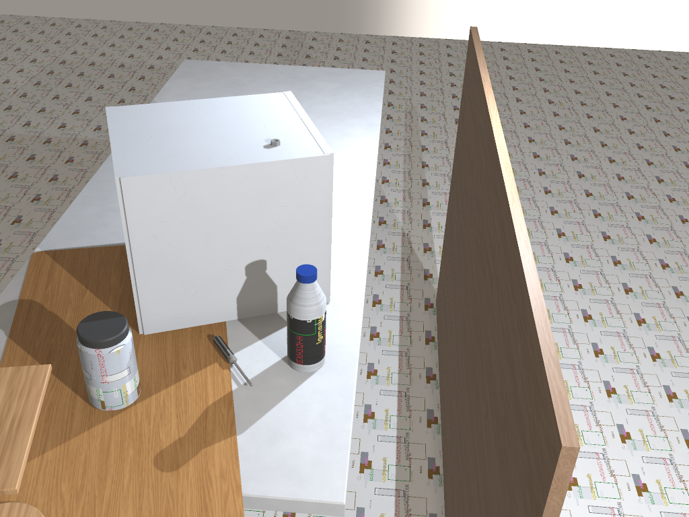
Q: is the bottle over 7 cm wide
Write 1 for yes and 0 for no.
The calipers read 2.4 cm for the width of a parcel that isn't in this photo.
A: 0.
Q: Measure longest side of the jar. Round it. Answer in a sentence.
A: The true length of the jar, not its pixel size, is 14 cm.
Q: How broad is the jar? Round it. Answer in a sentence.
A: For the jar, the width is 7 cm.
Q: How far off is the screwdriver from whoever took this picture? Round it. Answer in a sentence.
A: The screwdriver sits 112 cm from the camera.
